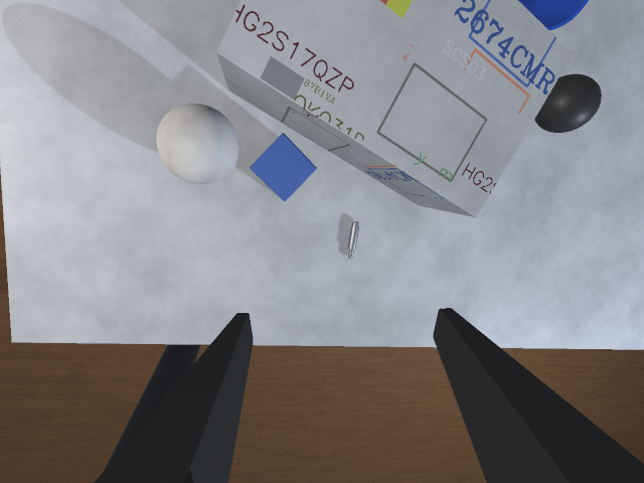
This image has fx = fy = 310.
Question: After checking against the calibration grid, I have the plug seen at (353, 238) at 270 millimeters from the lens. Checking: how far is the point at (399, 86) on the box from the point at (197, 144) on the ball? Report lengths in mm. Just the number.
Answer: 126

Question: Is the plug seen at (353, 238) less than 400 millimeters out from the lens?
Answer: Yes

